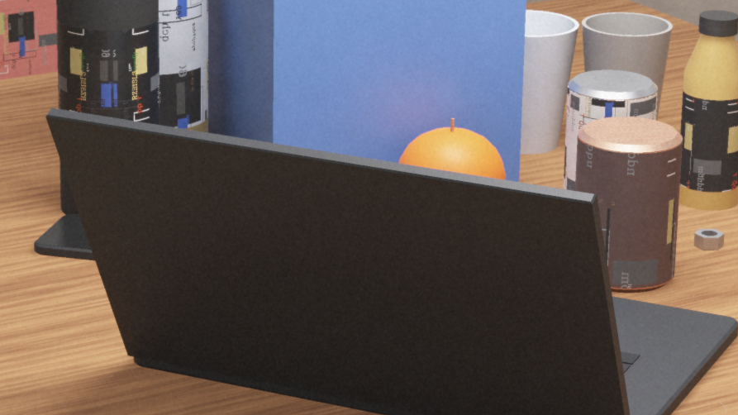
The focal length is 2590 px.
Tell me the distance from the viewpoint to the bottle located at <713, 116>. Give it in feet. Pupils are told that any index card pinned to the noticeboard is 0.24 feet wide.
6.5
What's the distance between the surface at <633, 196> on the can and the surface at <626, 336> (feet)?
0.4
